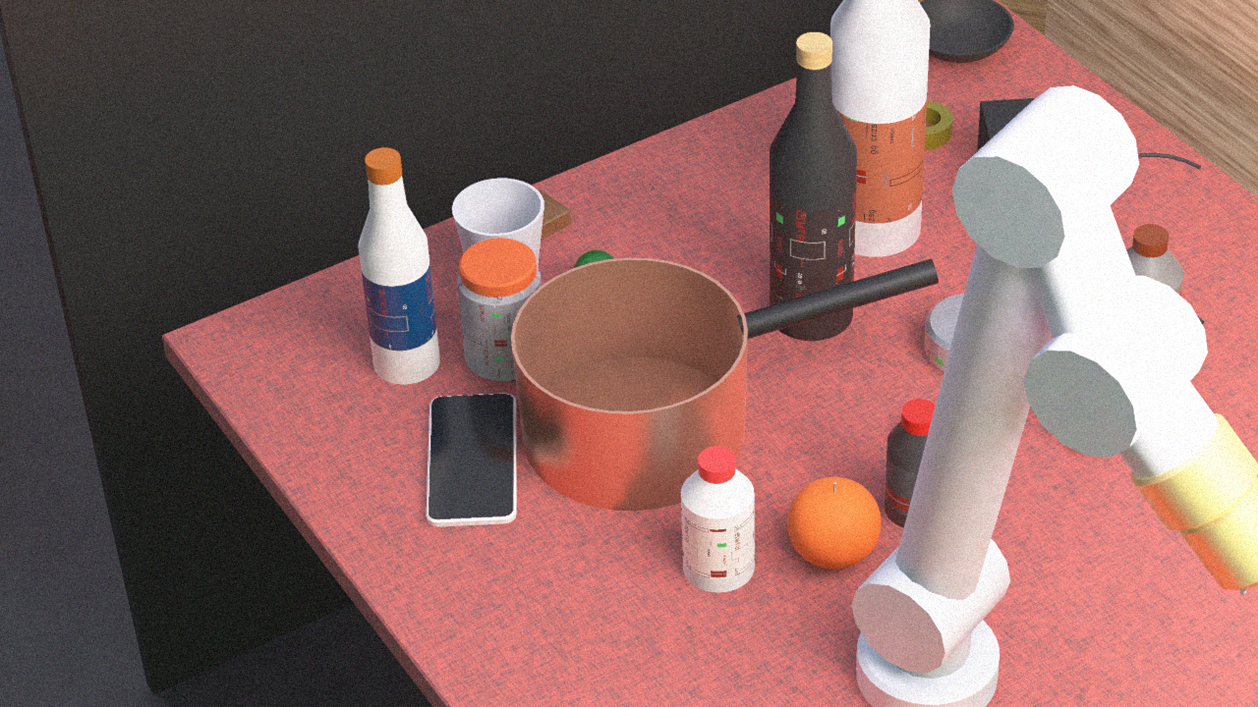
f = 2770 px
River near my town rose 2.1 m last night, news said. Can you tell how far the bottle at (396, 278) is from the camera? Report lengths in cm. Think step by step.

True span: about 5.8 cm
Opposite edges: (362, 270), (428, 261)
Span in the image = sqrt((428 - 362)^2 + (270 - 261)^2) = 67 px
Depth = focal length * true span / span in the image = 2770 * 5.8 / 67 = 239.8 cm
